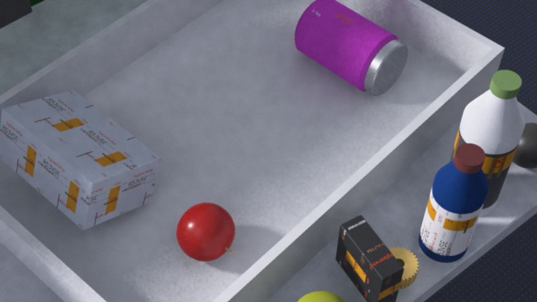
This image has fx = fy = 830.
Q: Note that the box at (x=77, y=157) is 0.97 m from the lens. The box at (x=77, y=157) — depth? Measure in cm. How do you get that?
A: Distance ~ 97.0 cm (from the question)
No estimate is needed, so the answer is 97.0 cm.
